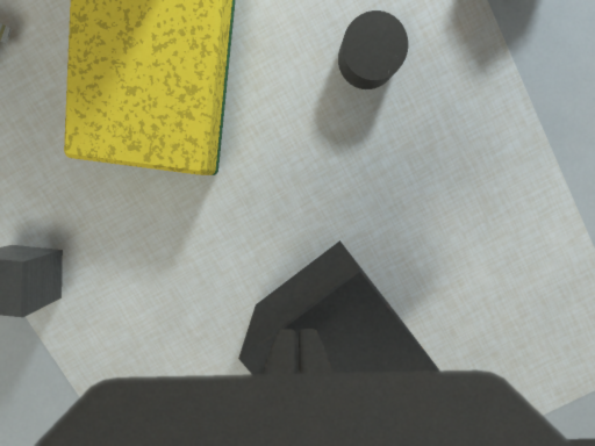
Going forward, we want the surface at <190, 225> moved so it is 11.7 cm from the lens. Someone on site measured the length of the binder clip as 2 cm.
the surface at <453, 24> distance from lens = 17.4 cm.
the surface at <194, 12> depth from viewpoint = 14.7 cm.
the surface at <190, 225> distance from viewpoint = 18.6 cm.
